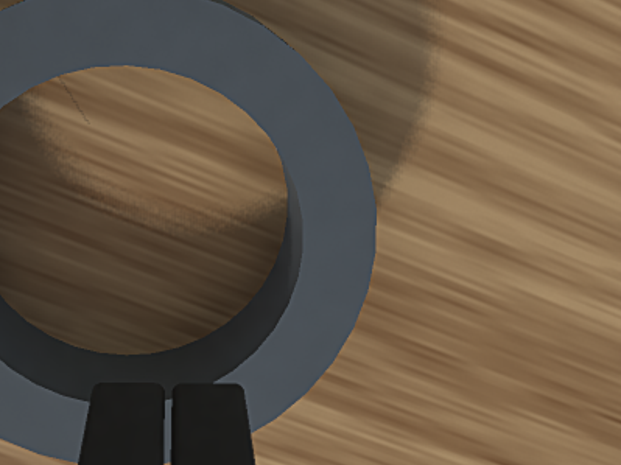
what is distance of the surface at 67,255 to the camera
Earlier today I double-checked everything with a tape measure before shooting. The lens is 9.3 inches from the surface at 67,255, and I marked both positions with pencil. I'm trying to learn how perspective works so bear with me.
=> The distance between the lens and the surface at 67,255 is 9.3 inches.
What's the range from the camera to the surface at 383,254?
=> The surface at 383,254 is at a depth of 9.9 inches.
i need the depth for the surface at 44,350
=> The range from the camera to the surface at 44,350 is 9.2 inches.
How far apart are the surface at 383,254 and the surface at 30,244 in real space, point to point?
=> Straight-line distance, the surface at 383,254 to the surface at 30,244: 4 inches.
